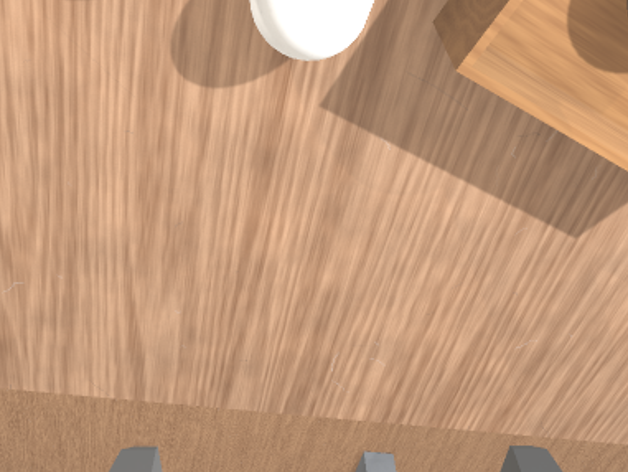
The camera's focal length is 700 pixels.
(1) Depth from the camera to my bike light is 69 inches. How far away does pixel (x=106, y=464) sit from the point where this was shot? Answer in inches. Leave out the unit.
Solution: 80.5
